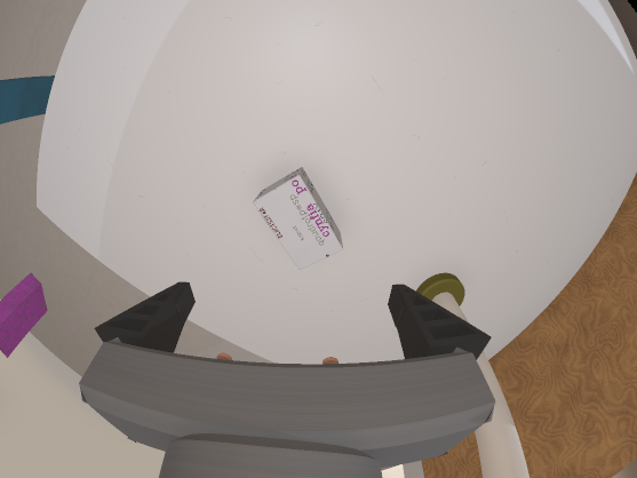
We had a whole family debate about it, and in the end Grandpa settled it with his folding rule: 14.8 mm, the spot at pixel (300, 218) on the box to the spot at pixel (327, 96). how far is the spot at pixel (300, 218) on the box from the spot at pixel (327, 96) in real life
Roughly 14.8 cm. The 14.8 mm figure must have the wrong number or unit.

